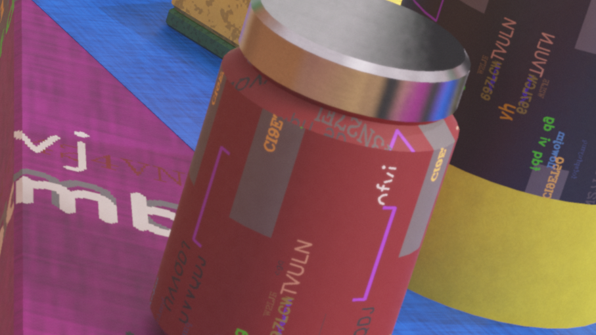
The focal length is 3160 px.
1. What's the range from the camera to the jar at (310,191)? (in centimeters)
78.5
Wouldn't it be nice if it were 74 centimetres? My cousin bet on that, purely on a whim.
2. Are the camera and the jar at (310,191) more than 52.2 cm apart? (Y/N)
Y
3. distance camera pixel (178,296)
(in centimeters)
81.1
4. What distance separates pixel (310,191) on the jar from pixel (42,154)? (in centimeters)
15.3
